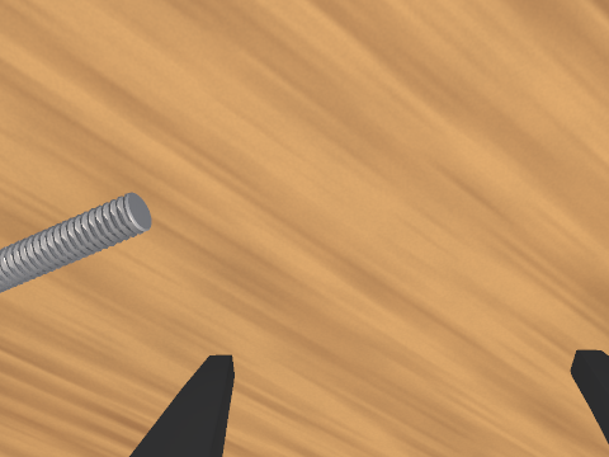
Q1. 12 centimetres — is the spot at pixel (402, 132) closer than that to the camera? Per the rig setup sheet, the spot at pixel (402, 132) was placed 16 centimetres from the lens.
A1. no

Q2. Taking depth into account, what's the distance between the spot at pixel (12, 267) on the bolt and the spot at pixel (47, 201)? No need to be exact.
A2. 2 centimetres

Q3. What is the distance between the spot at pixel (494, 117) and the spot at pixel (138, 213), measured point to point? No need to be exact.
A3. 11 centimetres

